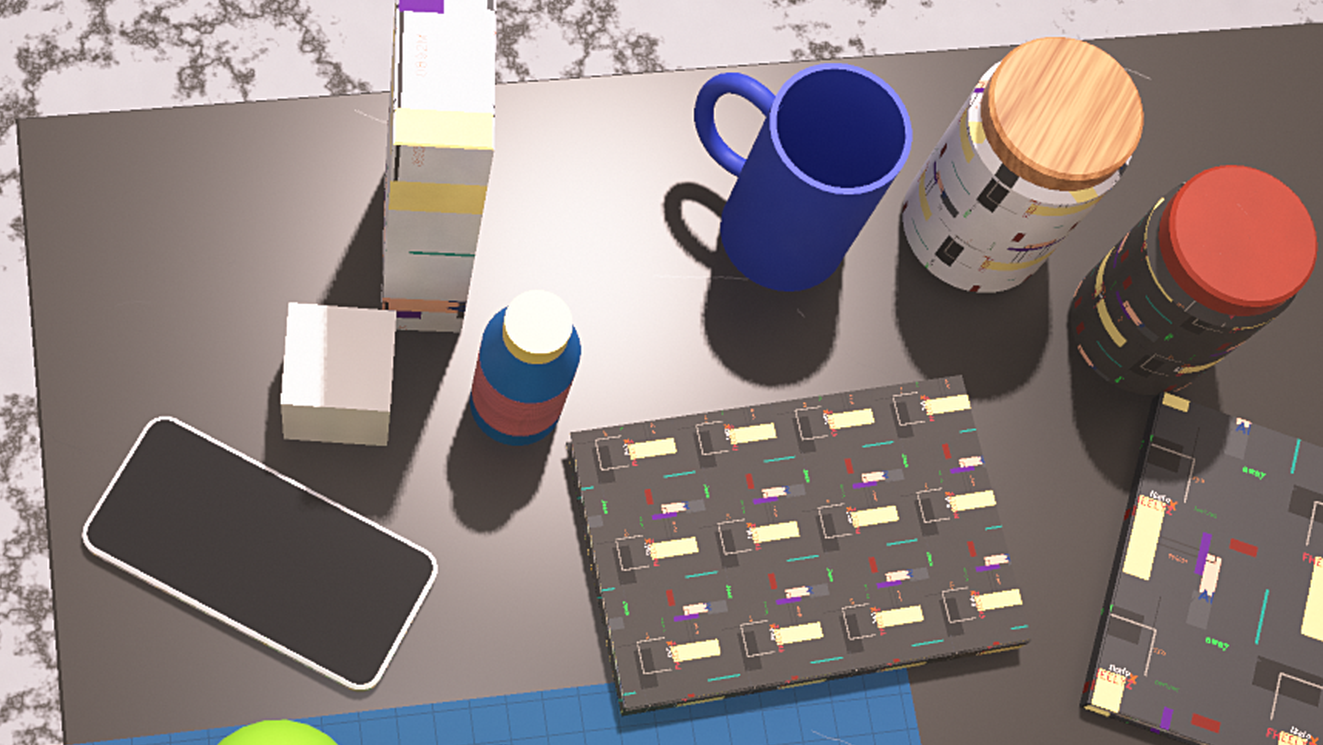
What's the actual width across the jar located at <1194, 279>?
roughly 7.5 cm
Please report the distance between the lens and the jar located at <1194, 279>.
roughly 82.1 cm
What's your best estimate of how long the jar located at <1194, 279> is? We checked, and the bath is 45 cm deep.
roughly 12.8 cm
